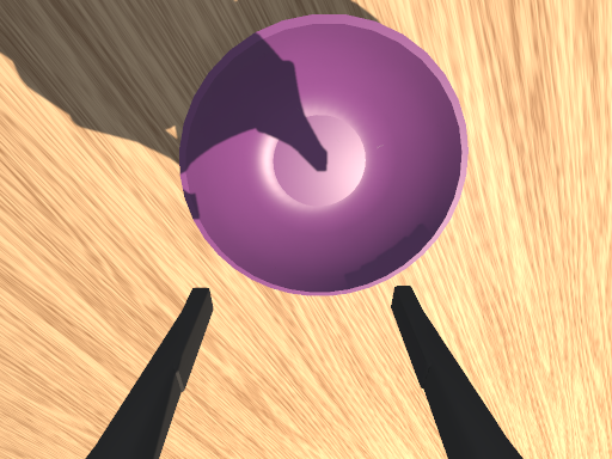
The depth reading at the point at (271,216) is 189 millimetres.
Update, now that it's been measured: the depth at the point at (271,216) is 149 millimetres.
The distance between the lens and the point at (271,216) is 149 millimetres.
